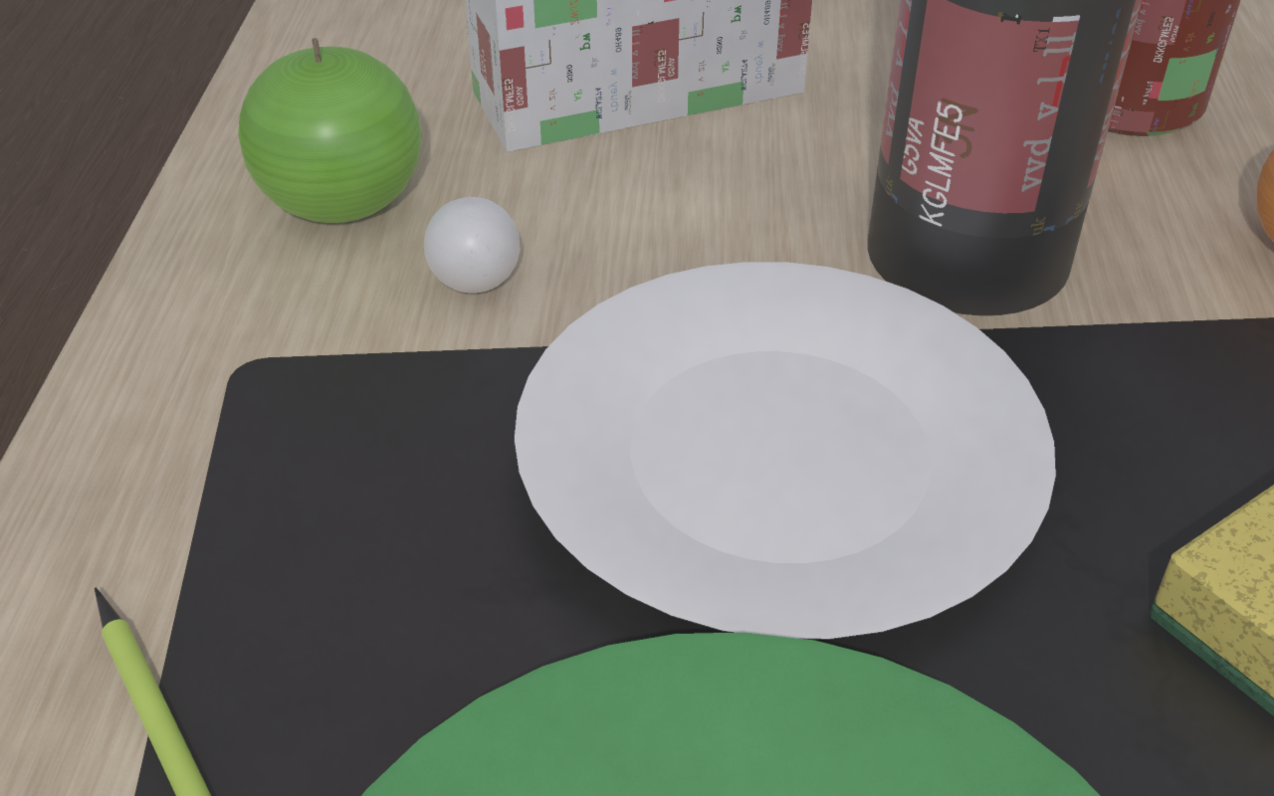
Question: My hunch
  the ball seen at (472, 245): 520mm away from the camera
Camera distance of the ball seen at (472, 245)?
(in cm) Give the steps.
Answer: Physical size ≈ 3.8 cm
Edges: (424, 245), (519, 245)
Apparent size = 519 − 424 = 95 px
Focal length ≈ 1410 px
Distance = focal length × physical size / apparent size = 1410 × 3.8 / 95 = 56.4 cm
